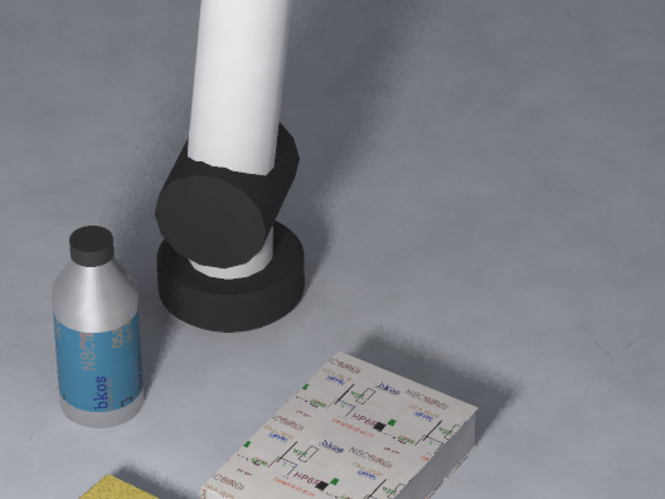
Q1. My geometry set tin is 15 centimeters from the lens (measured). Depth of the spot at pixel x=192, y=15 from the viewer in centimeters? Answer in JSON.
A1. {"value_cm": 287}

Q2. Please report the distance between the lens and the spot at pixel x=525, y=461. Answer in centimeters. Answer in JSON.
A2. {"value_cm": 243}

